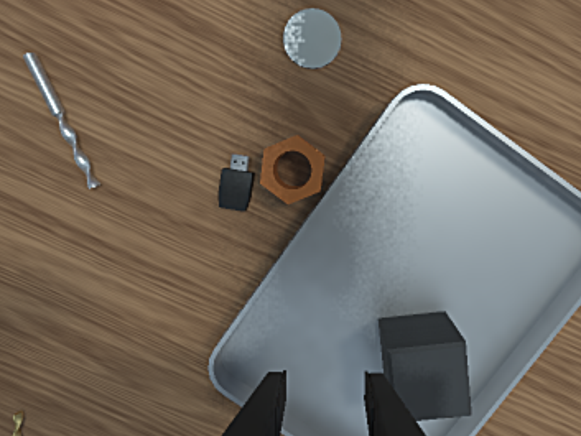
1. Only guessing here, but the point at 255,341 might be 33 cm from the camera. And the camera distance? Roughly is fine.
About 20 cm
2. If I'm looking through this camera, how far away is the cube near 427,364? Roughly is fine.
About 16 cm
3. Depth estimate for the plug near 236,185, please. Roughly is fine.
About 18 cm
